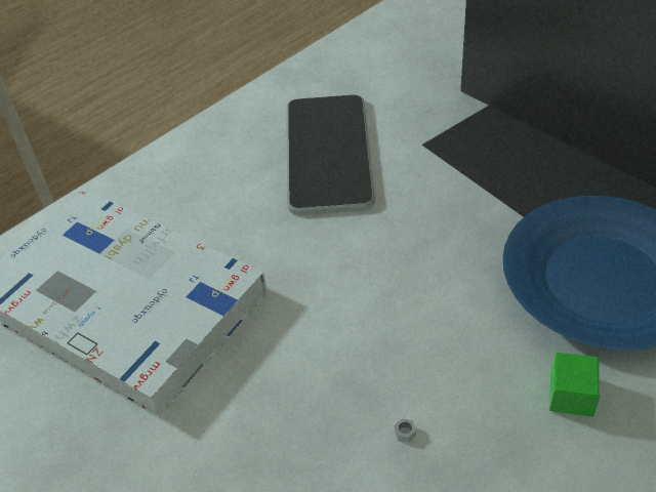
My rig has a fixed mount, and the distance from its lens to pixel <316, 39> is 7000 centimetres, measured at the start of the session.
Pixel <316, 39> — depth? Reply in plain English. 7000 centimetres can't be right. It looks like about 245.6 centimetres.
